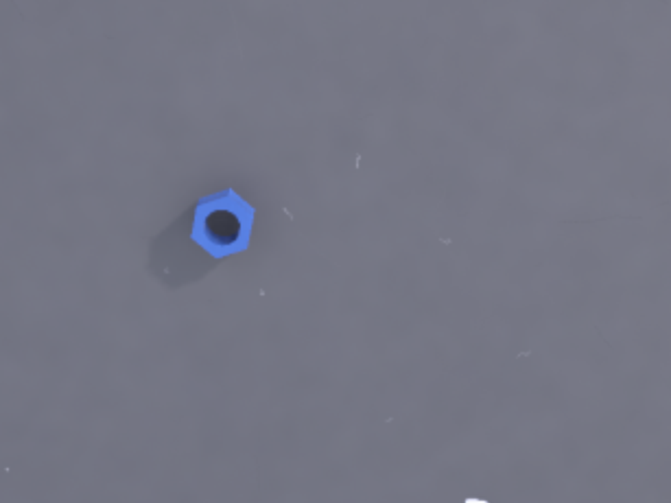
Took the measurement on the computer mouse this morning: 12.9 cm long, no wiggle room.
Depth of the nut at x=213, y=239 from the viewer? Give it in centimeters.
around 26.8 cm
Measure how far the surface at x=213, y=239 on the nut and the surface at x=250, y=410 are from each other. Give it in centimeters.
around 5.9 cm
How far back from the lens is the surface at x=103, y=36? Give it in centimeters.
around 25.5 cm
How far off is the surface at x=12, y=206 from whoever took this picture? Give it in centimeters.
around 26.8 cm
